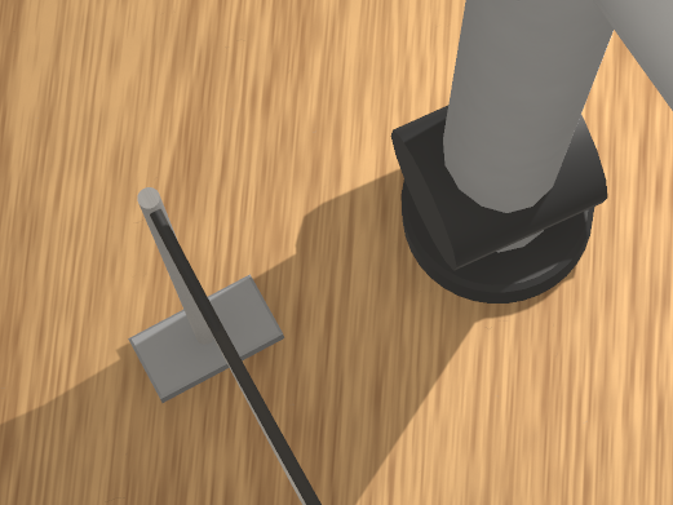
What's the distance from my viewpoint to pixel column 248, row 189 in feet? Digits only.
5.3
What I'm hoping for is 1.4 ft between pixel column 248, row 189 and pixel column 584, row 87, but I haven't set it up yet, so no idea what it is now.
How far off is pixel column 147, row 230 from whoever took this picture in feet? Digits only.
5.3
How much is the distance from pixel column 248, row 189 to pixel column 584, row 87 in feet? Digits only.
1.5
